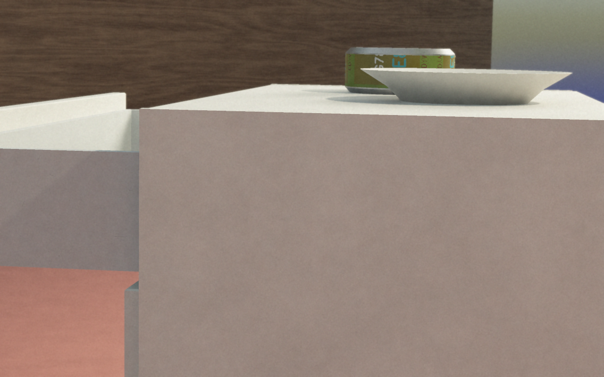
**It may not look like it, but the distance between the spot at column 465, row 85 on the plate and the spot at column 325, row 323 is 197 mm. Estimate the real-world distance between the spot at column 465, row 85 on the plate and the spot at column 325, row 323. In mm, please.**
197 mm.

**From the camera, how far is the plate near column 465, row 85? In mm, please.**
789 mm.

